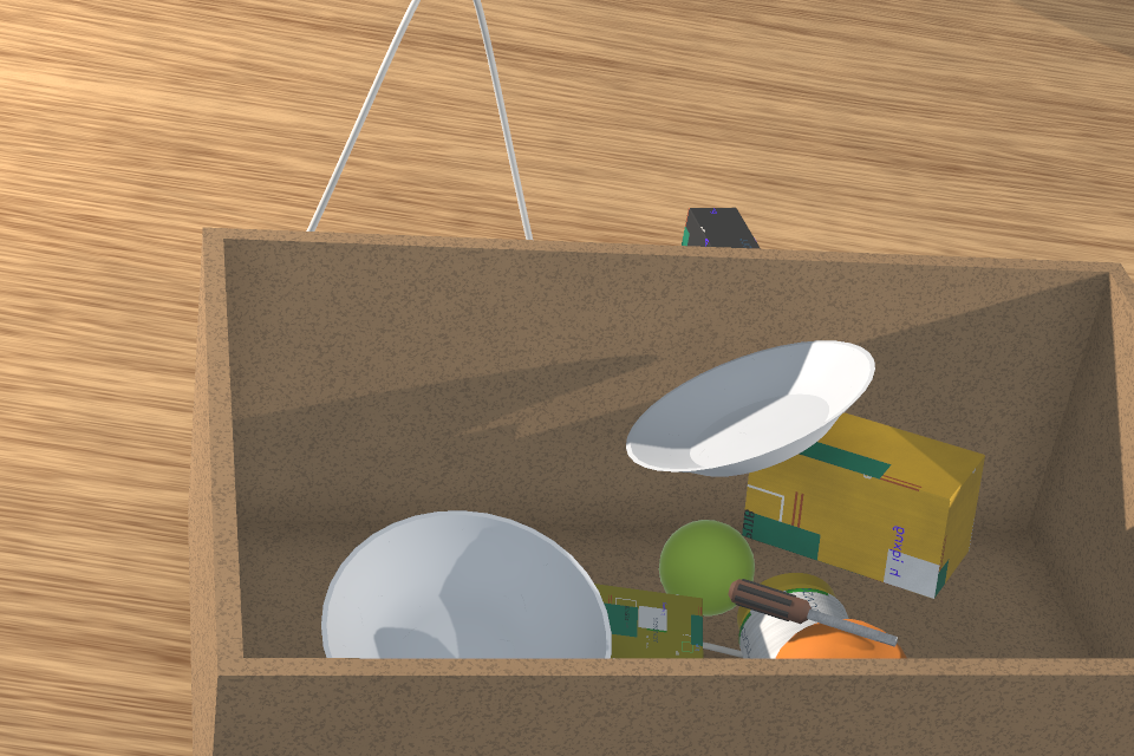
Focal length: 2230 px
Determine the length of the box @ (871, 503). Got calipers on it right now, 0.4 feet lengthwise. 0.4 feet
